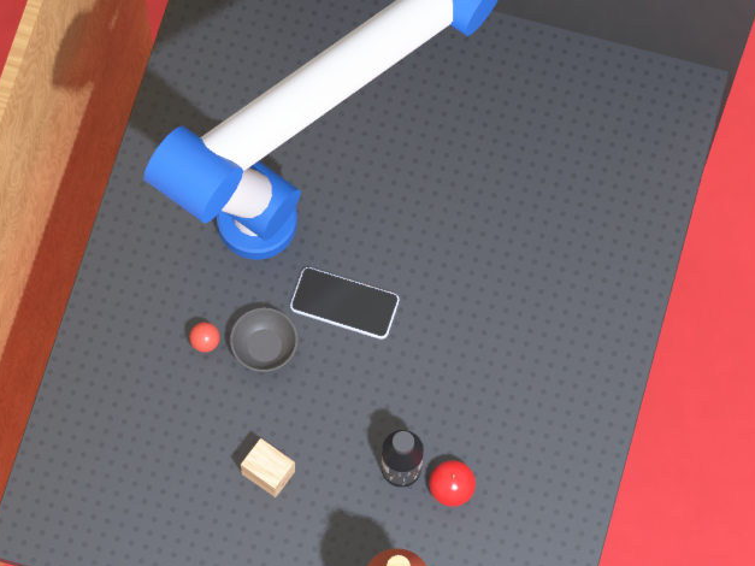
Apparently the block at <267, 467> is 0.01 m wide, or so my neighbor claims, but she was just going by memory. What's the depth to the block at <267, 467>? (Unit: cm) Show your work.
Actual span: about 6.5 cm
Edge pixels: (249, 454), (286, 481)
Span in the image = sqrt((286 - 249)^2 + (481 - 454)^2) = 46 px
Focal length: about 2780 px
Depth = focal length * actual span / span in the image = 2780 * 6.5 / 46 = 392.8 cm
